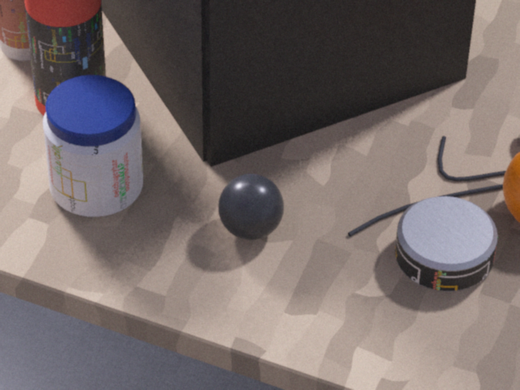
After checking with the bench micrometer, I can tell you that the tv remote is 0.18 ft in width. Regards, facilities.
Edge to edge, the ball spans 0.2 ft.
